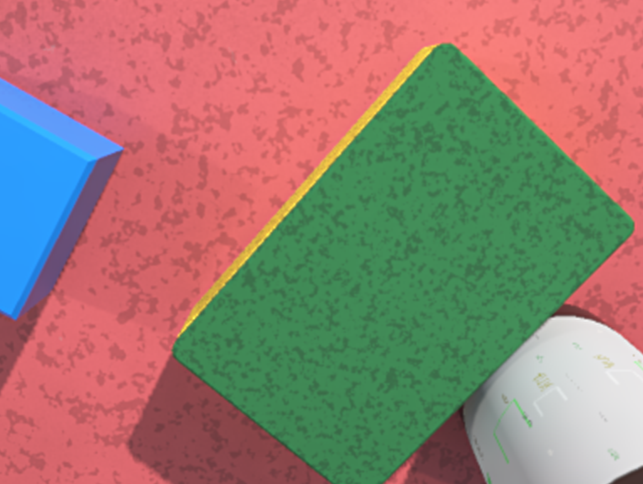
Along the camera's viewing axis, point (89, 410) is 237 mm out.
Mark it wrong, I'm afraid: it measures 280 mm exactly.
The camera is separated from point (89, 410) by 280 mm.
